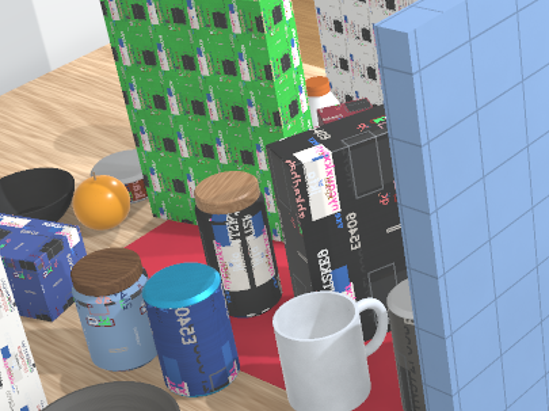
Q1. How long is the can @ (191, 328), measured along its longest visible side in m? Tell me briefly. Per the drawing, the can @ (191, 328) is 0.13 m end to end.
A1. 0.13 m.

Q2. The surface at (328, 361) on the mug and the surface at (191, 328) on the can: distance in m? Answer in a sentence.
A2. It comes to 0.14 m.

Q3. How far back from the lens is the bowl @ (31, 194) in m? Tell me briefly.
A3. 1.7 m.

